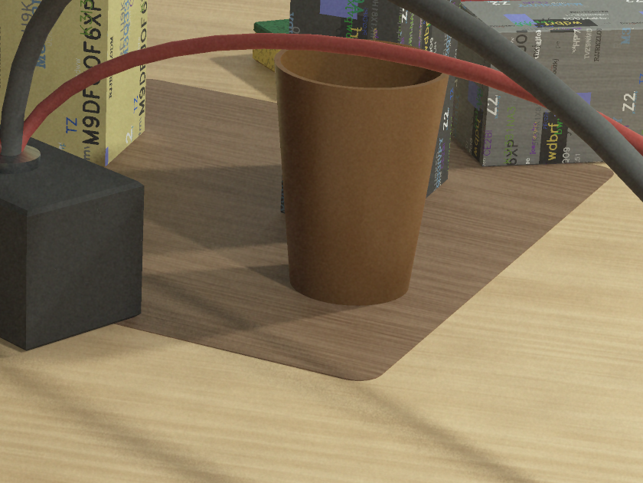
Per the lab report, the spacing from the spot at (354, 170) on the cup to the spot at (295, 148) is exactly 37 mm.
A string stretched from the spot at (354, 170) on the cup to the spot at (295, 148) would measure 37 mm.
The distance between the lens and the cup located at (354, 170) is 1275 mm.
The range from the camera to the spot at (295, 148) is 1287 mm.
